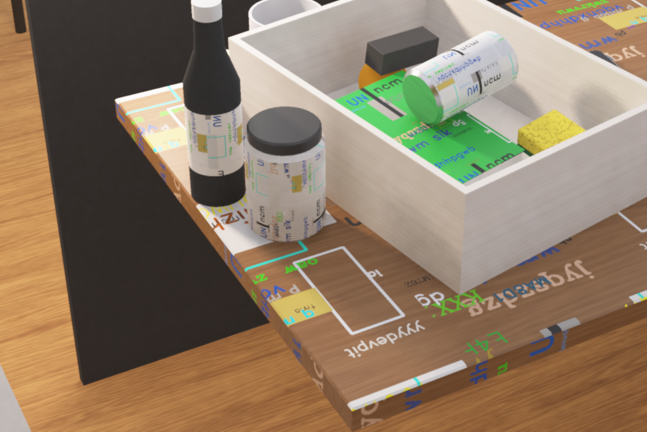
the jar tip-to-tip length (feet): 0.5
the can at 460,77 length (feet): 0.4
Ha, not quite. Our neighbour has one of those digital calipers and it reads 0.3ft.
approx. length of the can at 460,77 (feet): 0.3
